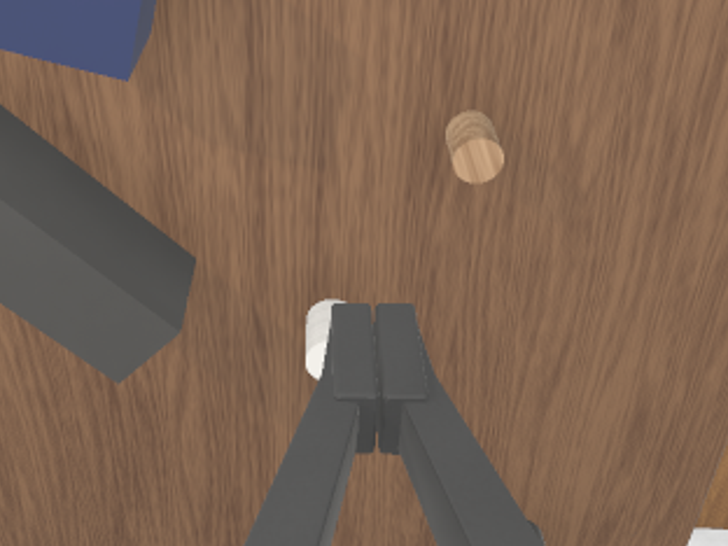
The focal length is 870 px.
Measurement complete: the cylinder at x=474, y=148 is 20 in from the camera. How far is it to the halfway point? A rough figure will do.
10 in
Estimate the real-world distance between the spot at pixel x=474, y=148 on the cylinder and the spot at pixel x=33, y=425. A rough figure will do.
Roughly 16 in
